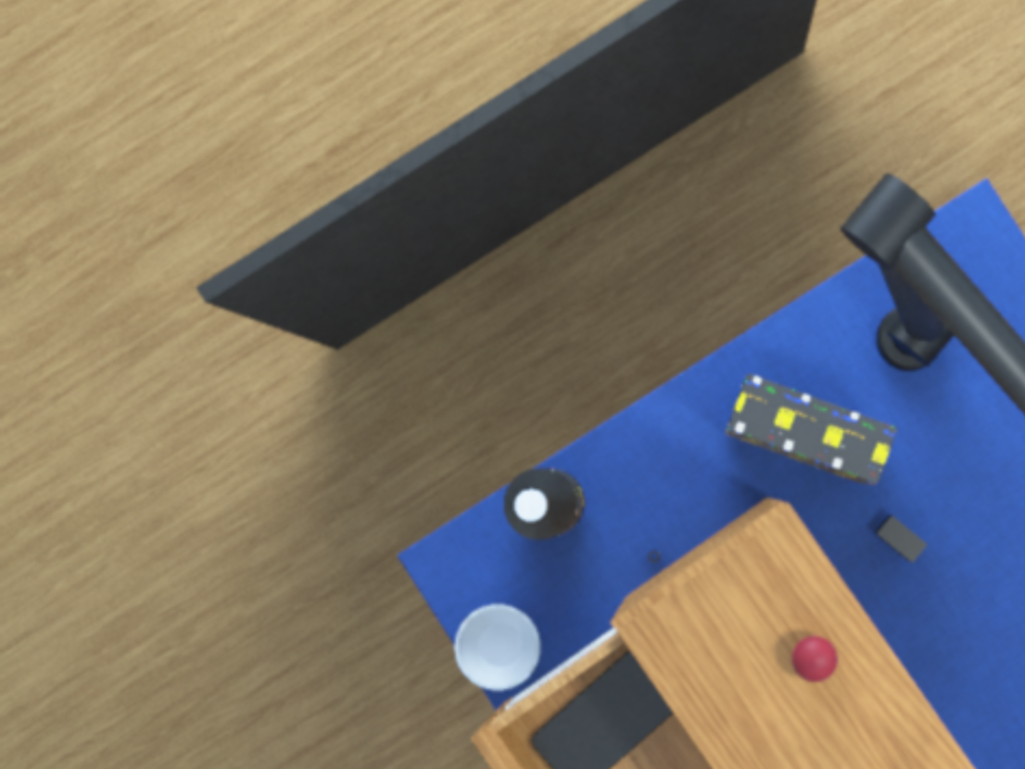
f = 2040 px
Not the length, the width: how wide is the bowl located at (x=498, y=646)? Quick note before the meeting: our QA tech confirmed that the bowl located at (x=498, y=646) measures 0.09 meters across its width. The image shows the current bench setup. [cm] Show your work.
True size: about 9.0 cm (as stated)
Answer: 9.0 cm
